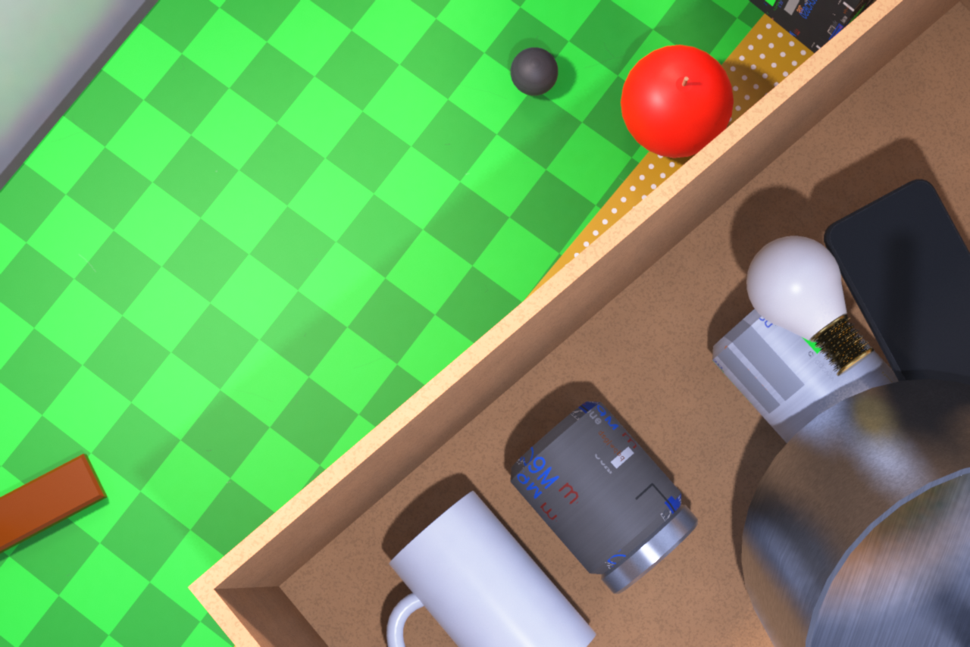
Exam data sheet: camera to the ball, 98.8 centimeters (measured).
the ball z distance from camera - 98.8 centimeters
